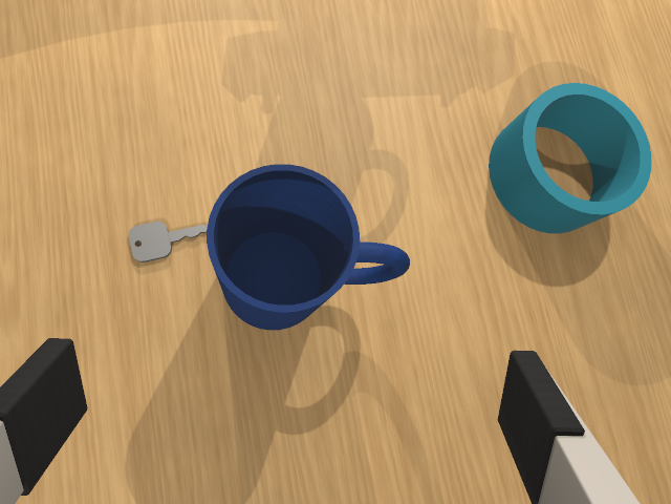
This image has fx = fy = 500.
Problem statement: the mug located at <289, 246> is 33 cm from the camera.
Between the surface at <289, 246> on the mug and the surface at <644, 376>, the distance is 26.8 cm.
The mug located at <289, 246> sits 33 cm from the camera.
